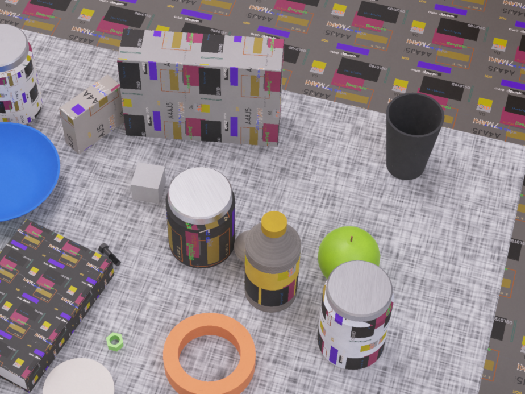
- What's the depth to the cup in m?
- Approximately 1.57 meters
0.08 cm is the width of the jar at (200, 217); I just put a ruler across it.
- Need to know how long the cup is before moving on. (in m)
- Approximately 0.12 meters
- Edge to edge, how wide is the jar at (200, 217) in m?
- I think there's been a mix-up: it looks like 0.08 meters, not 0.08 cm.
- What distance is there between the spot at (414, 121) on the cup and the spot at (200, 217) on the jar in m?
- Approximately 0.35 meters
